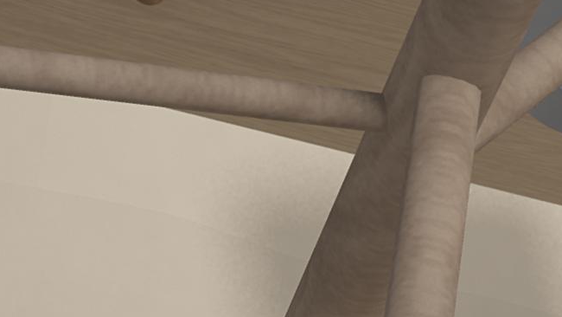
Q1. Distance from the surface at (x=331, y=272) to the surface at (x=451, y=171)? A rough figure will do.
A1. 9 cm

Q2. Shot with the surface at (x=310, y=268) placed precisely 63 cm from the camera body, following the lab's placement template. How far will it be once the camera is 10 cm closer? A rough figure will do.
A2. 53 cm

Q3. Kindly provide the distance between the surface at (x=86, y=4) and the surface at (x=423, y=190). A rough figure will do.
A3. 167 cm

